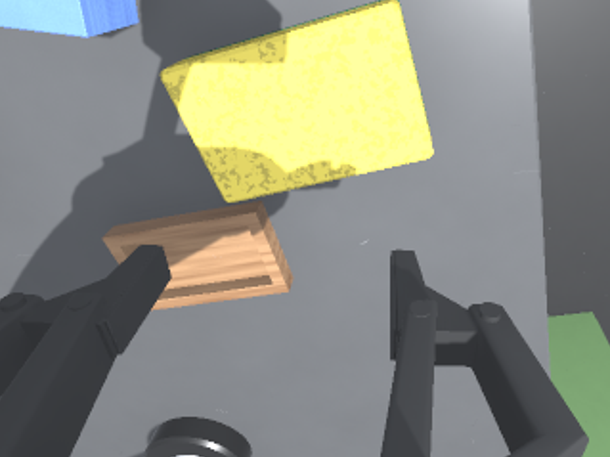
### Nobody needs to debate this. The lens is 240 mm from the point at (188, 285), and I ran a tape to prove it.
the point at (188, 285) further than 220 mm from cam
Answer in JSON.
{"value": true}

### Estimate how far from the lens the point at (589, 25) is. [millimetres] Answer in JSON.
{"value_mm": 648}

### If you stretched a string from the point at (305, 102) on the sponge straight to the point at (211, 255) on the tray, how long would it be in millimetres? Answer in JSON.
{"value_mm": 106}

